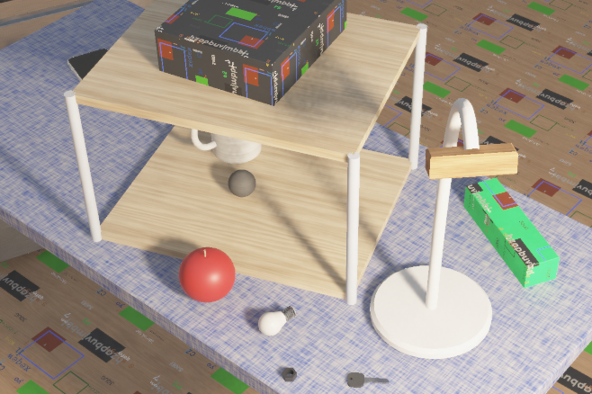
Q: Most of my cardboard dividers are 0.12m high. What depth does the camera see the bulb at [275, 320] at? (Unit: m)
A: 1.4m.
